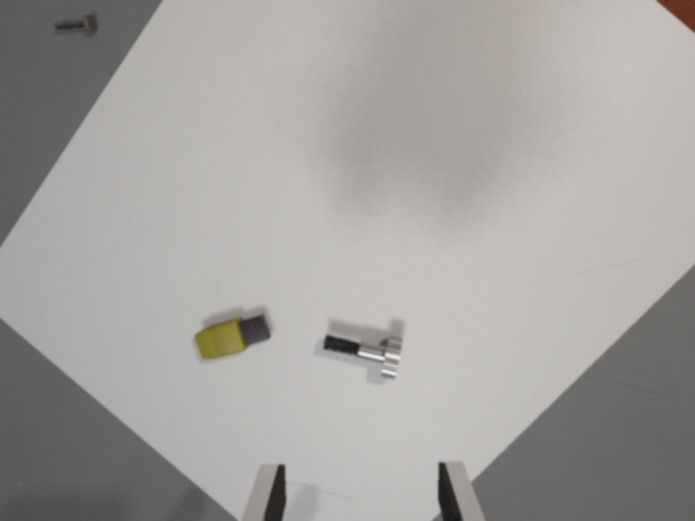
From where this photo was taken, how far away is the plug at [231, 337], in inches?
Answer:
9.3 inches
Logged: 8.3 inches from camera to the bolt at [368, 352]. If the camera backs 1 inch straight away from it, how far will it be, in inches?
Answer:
9.3 inches
